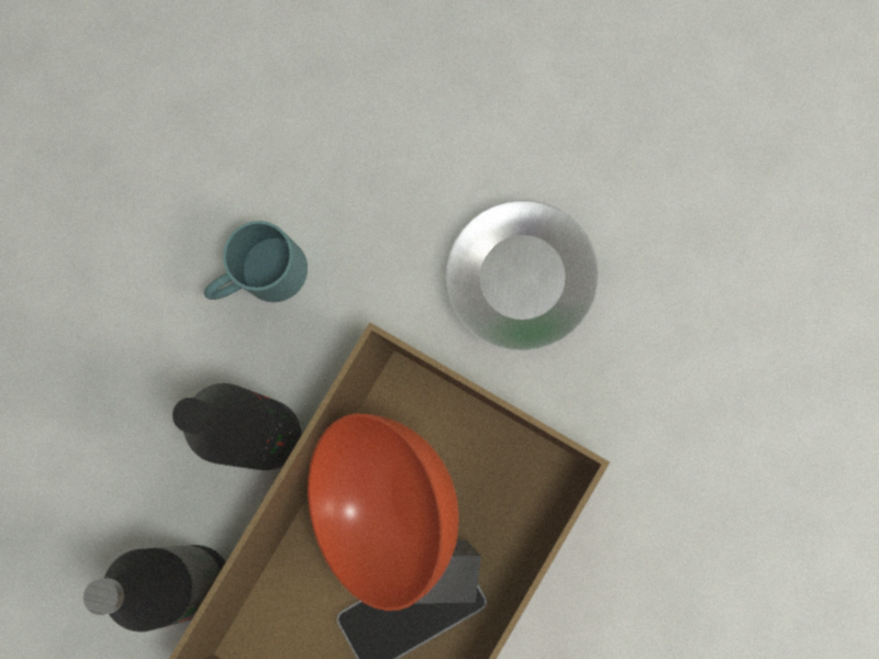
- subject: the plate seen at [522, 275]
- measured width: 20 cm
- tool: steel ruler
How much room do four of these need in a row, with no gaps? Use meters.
0.8m
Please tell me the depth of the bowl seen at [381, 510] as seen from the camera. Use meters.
approximately 1.75m
